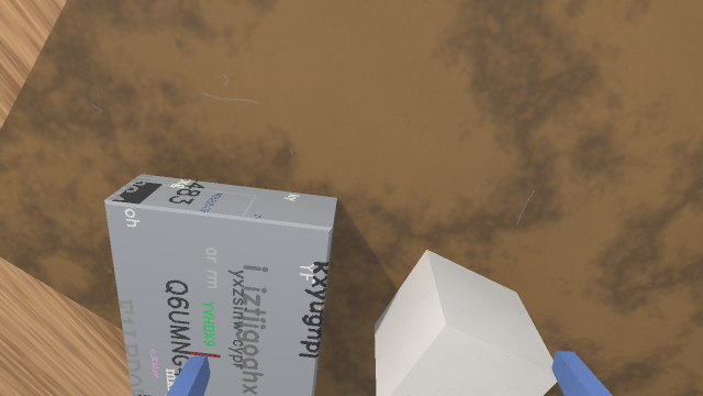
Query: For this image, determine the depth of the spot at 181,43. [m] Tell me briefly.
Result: Looks like 0.121 metres.
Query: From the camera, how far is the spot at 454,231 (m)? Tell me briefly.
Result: Maybe 0.143 metres.
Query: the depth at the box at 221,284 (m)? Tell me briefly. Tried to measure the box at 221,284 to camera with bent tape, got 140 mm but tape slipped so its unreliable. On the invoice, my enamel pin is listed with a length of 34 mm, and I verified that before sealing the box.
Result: That's 0.128 metres.
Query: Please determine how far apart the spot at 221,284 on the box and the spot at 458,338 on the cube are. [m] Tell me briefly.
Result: It comes to 0.072 metres.
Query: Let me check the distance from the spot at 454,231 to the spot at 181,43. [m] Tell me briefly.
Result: Around 0.105 metres, point to point.
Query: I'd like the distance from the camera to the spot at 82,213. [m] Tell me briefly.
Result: I'd estimate 0.145 metres.
